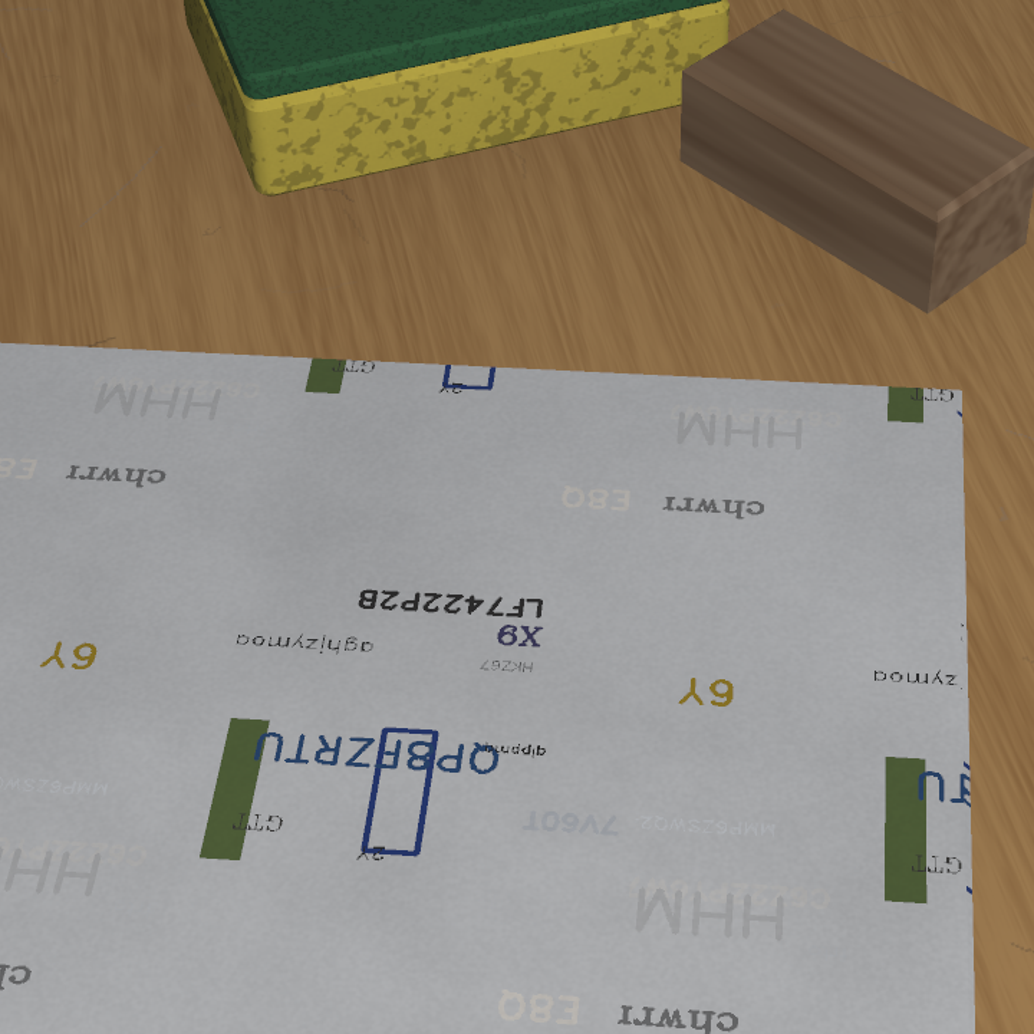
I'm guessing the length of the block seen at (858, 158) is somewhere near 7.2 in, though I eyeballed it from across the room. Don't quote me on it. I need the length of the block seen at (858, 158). close to 2.7 in
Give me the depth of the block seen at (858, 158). 19.1 in, roughly.
